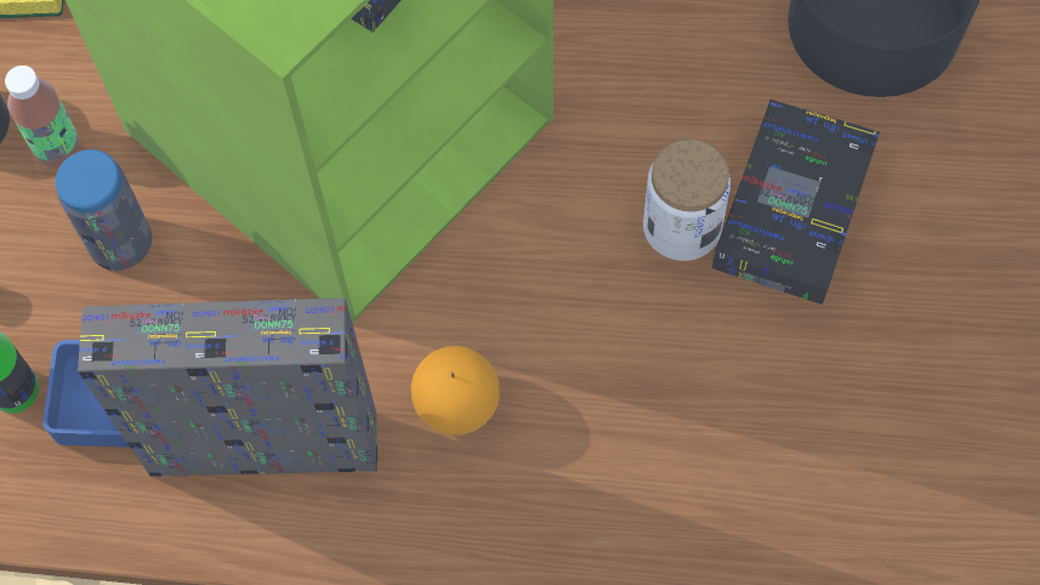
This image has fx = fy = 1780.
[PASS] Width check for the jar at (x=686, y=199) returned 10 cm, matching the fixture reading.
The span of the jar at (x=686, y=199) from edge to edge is 10 cm.
